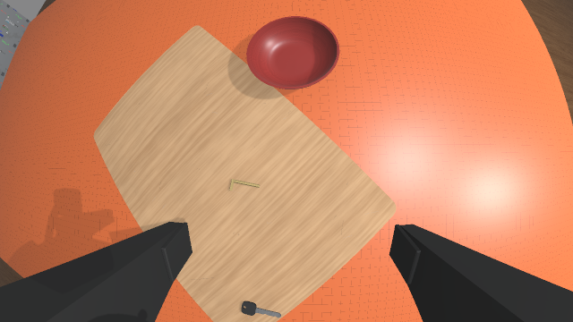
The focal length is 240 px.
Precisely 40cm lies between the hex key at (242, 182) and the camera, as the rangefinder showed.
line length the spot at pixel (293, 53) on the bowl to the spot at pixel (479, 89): 39.9cm
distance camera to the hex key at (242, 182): 40cm
